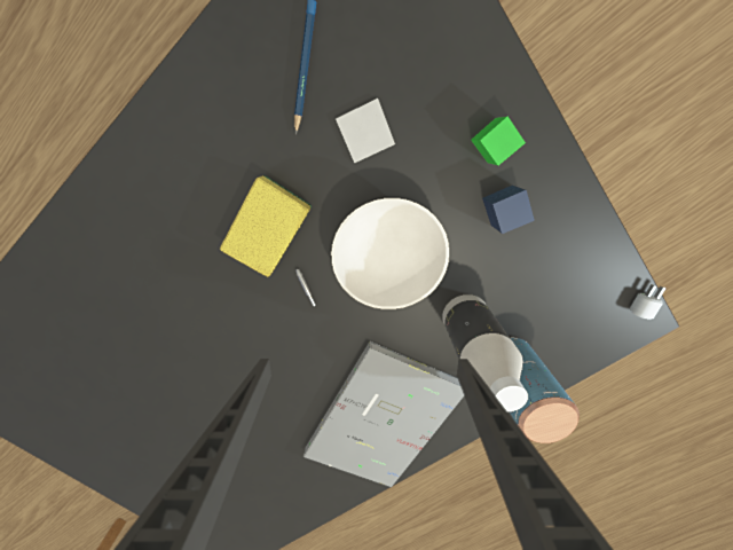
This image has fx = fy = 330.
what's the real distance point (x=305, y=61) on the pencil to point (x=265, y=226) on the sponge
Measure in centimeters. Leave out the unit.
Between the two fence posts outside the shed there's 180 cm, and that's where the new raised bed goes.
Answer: 17.1
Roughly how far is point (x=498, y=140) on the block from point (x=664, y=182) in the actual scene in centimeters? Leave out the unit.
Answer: 125.5
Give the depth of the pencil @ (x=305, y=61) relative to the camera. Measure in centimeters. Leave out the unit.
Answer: 32.9
